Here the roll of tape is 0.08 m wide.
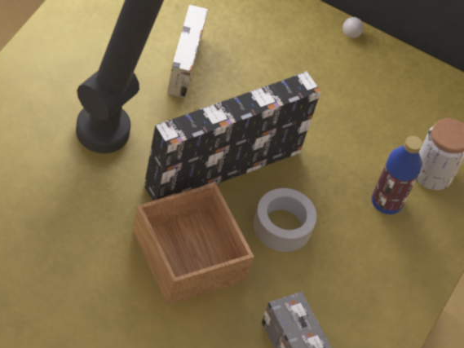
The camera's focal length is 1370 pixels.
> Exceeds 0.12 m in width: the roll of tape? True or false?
False.
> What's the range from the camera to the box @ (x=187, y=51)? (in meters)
It's 1.97 m away.
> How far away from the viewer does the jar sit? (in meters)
1.88 m.
